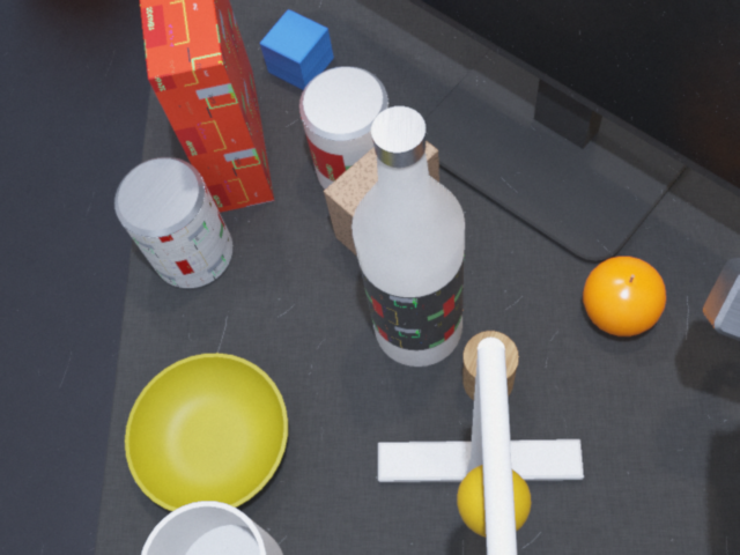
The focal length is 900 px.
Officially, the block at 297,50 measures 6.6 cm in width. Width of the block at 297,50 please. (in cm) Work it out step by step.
Real size = 6.6 cm (given)
So the width is 6.6 cm.
